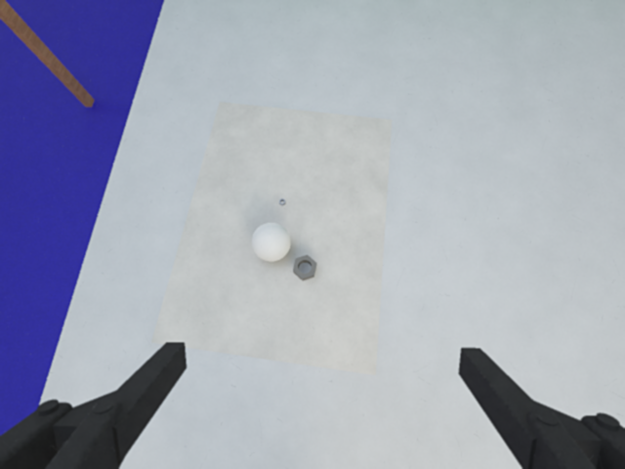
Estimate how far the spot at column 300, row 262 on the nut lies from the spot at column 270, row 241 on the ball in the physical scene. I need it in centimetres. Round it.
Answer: ~6 cm.
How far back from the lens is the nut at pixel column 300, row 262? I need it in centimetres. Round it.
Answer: ~48 cm.
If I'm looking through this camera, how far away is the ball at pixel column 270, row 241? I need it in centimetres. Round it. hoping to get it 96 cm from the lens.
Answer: ~44 cm.
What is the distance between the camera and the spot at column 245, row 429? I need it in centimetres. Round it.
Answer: ~42 cm.
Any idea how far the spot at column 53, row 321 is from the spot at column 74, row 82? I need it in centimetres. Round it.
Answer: ~118 cm.
